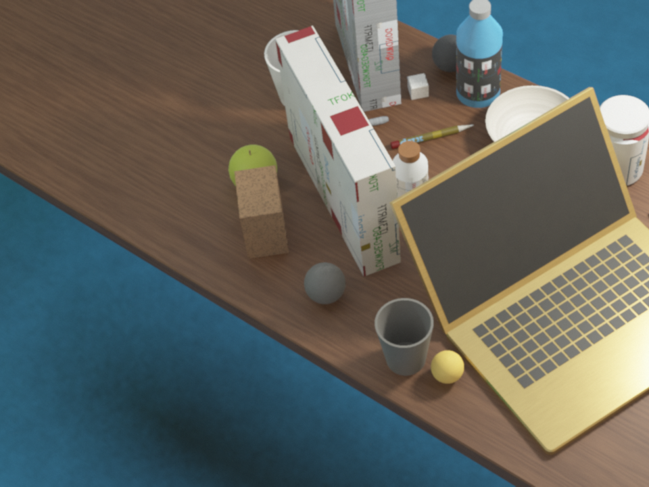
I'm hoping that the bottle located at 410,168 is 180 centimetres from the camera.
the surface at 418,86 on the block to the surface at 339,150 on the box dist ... 35 centimetres
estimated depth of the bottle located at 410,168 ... 189 centimetres
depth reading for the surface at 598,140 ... 185 centimetres
